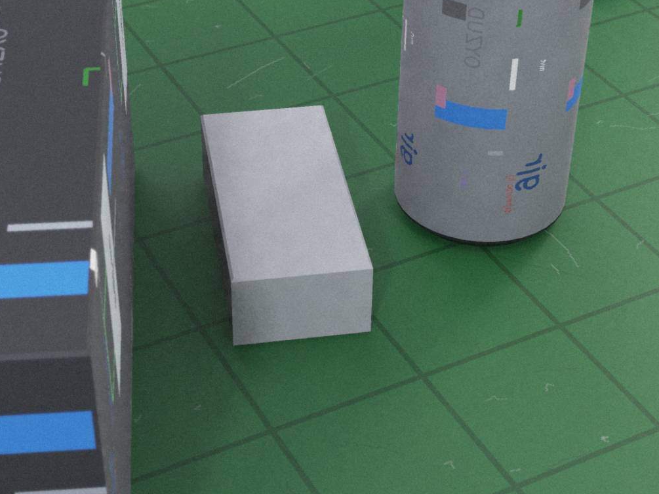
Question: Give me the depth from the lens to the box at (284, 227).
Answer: 40.6 centimetres, roughly.

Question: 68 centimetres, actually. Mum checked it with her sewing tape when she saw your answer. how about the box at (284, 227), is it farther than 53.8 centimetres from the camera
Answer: Yes

